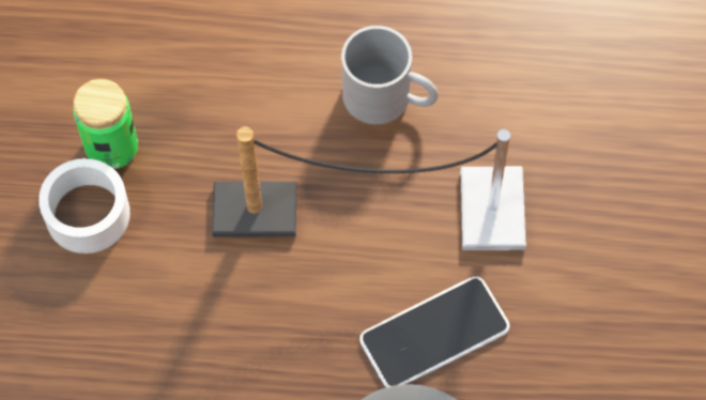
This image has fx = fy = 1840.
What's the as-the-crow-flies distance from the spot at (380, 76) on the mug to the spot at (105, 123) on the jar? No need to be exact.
roughly 0.3 m
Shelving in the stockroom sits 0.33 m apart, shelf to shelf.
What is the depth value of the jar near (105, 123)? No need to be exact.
Estimated at 2 m.
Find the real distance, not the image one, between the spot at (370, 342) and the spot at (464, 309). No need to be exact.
My estimate is 0.1 m.
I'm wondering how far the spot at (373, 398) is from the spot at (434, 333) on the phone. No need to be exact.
0.1 m
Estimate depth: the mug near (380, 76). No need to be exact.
2.2 m from the camera.
